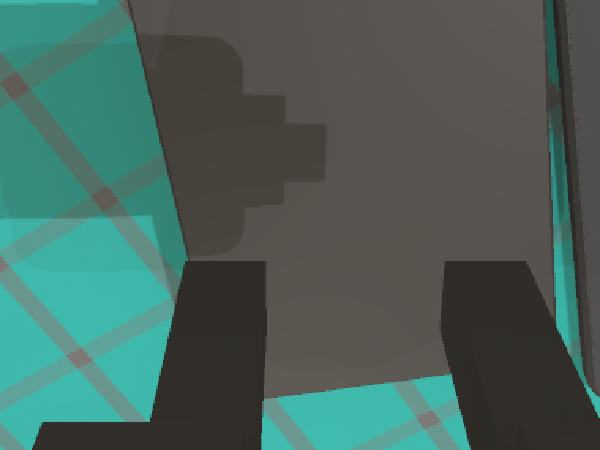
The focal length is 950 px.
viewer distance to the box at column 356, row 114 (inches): 8.5
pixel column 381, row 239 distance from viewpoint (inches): 9.1
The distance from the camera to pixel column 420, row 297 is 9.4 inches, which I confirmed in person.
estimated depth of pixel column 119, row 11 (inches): 8.9
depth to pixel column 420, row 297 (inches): 9.4
